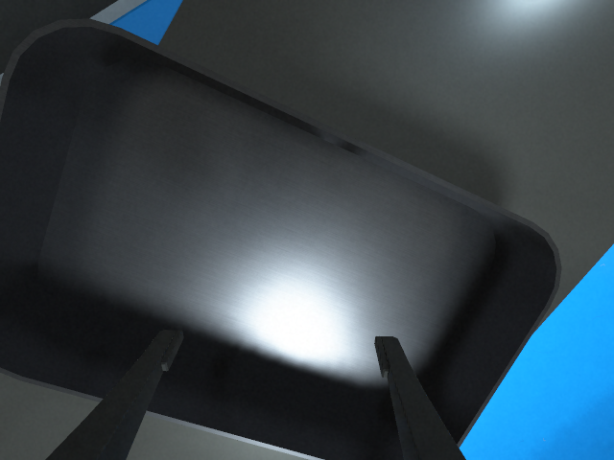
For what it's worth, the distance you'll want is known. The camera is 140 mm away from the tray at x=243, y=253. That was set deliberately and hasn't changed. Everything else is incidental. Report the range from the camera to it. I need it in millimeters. 140 mm
